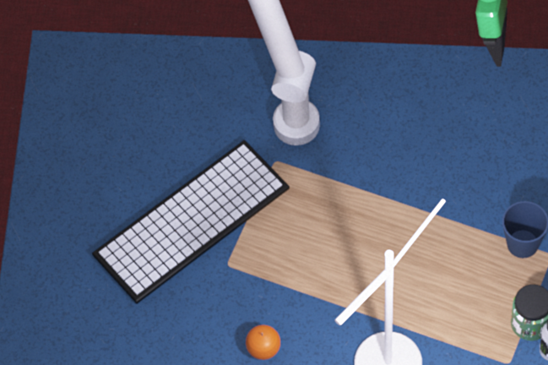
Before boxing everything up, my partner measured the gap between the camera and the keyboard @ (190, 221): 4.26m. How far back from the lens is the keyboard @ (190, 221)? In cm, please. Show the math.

Depth = 426.0 cm (from the question)
Answer: 426.0 cm
